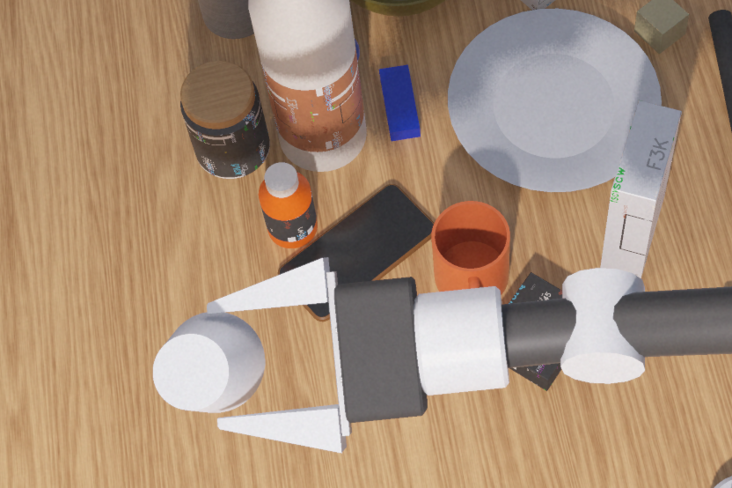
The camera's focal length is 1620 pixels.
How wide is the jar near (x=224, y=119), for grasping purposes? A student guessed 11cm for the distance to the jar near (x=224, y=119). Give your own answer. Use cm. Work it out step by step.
Depth ≈ 152.4 cm
Opposite edges: (188, 131), (261, 107)
Span in the image = sqrt((261 - 188)^2 + (131 - 107)^2) = 77 px
Real span = depth * span in the image / focal length = 152.4 * 77 / 1620 = 7.2 cm
